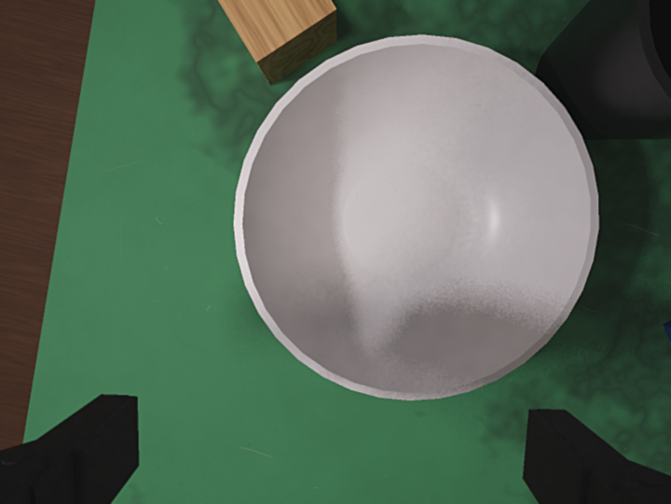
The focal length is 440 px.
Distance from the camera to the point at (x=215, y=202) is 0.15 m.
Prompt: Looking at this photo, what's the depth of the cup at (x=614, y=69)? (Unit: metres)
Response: 0.095

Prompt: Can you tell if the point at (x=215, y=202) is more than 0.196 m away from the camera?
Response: no

